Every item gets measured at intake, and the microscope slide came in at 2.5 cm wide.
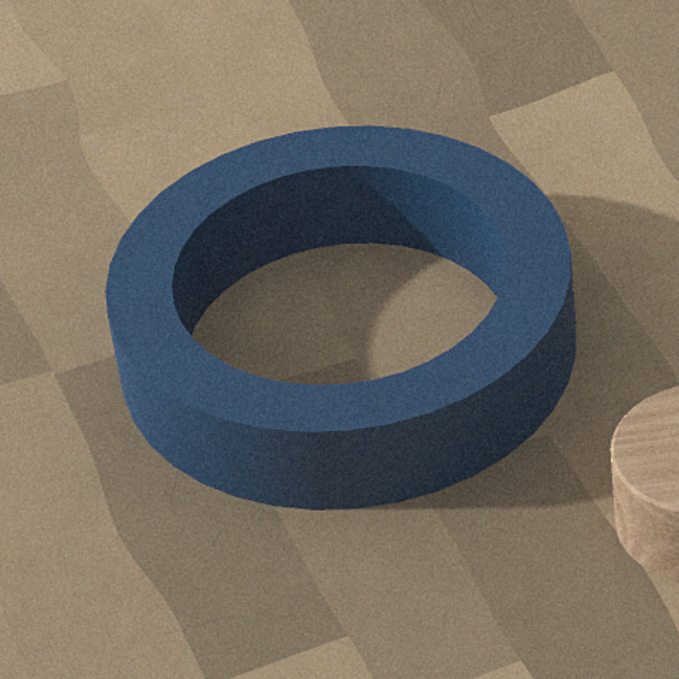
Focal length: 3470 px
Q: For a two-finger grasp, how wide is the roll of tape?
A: about 10.3 cm
